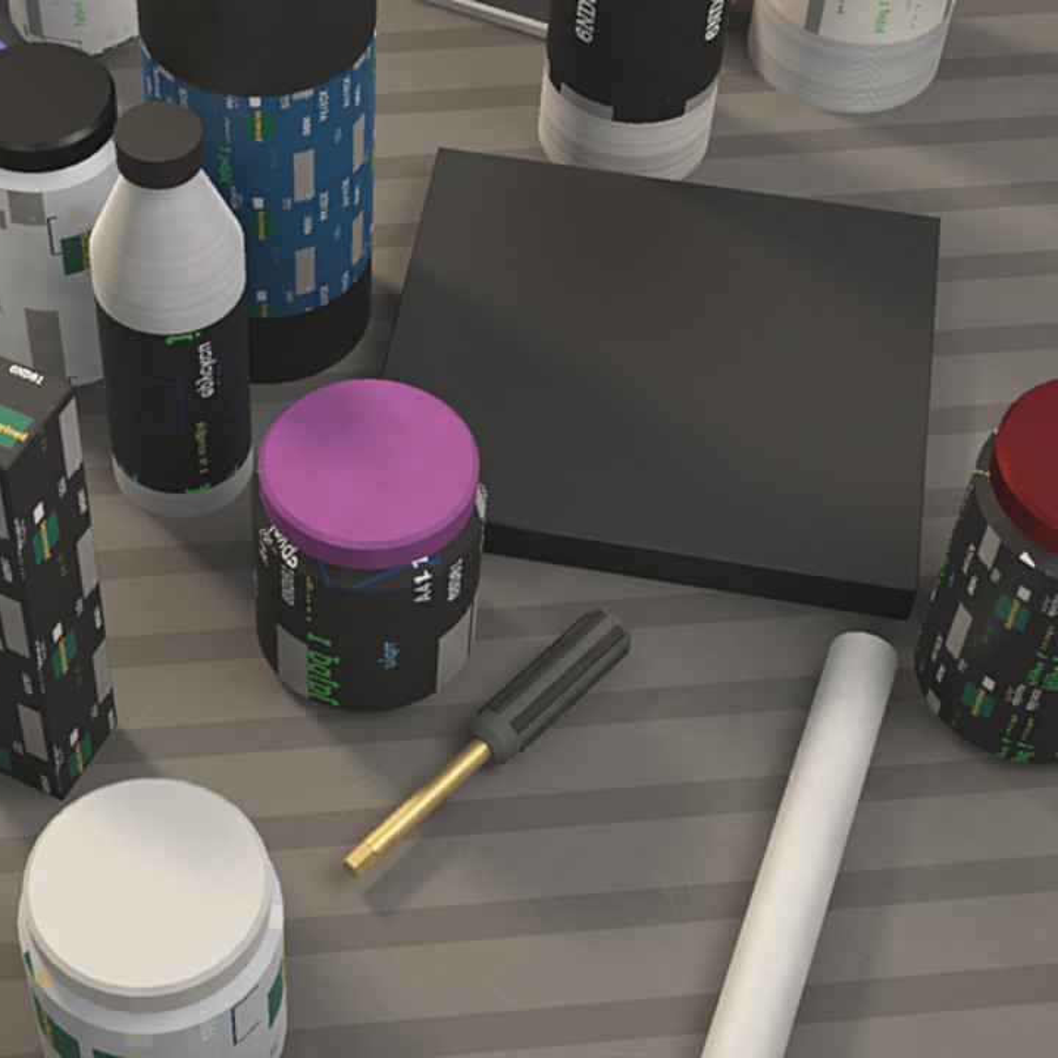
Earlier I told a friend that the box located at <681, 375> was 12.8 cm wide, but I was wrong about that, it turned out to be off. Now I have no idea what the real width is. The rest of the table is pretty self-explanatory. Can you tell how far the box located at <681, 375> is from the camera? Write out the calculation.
True size ≈ 21.5 cm
Opposite edges: (390, 344), (927, 419)
Size in the image = sqrt((927 - 390)^2 + (419 - 344)^2) = 542 px
Focal length ≈ 2370 px
Distance from the camera = focal length * true size / size in the image = 2370 * 21.5 / 542 = 94.0 cm
